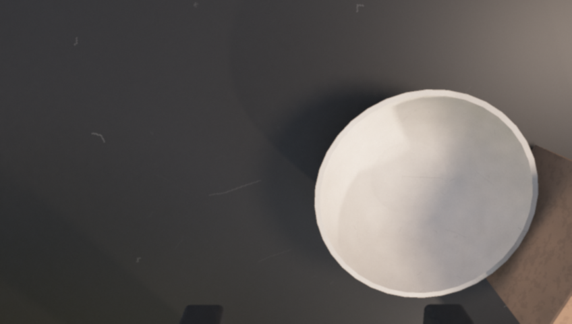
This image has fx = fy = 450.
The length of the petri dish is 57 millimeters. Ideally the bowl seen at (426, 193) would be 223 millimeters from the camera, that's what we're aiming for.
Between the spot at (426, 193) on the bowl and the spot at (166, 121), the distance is 183 millimeters.
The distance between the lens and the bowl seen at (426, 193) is 304 millimeters.
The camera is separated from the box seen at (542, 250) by 249 millimeters.
